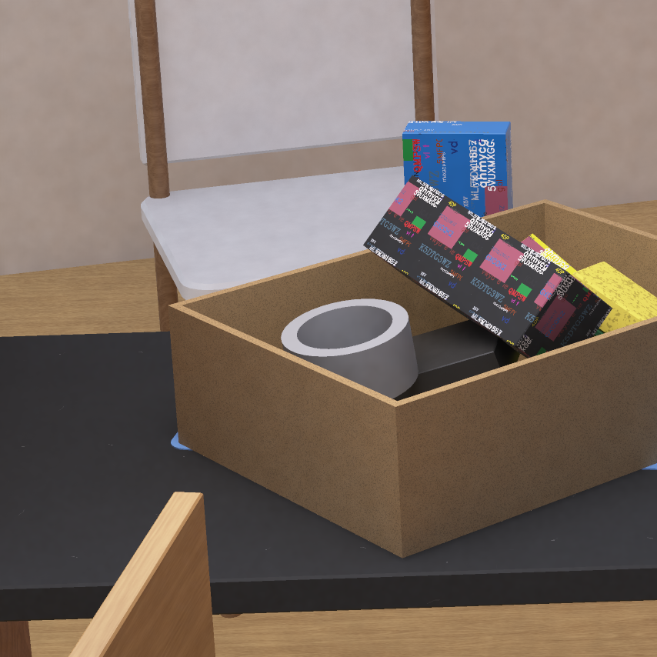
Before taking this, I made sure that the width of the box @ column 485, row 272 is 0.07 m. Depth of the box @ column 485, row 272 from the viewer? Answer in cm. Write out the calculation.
Real span ≈ 7.0 cm (as stated)
Edges: (462, 314), (513, 238)
Span in pixels = √((513 - 462)² + (314 - 238)²) = 92 px
Focal length ≈ 2570 px
Depth = focal length × real span / span in pixels = 2570 × 7.0 / 92 = 195.5 cm
